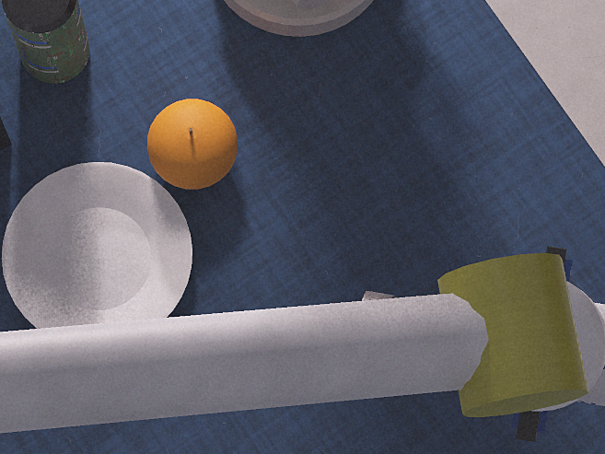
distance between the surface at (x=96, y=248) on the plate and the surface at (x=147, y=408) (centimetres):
61
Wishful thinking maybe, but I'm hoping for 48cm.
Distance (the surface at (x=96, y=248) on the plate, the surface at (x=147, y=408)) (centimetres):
61
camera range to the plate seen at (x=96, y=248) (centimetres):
172
